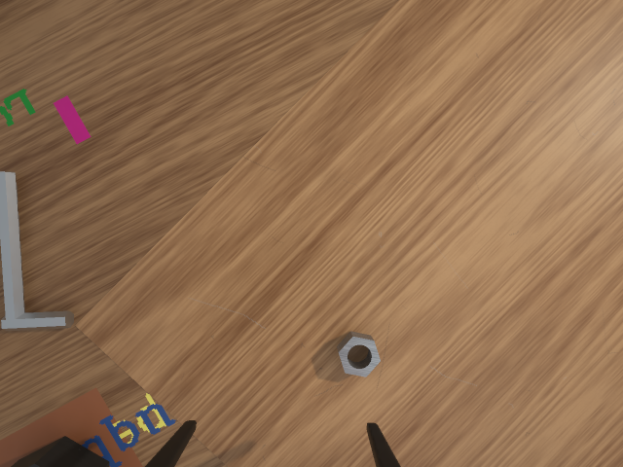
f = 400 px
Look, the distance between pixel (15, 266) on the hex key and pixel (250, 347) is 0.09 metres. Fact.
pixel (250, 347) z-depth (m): 0.16
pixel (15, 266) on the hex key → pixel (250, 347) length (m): 0.09
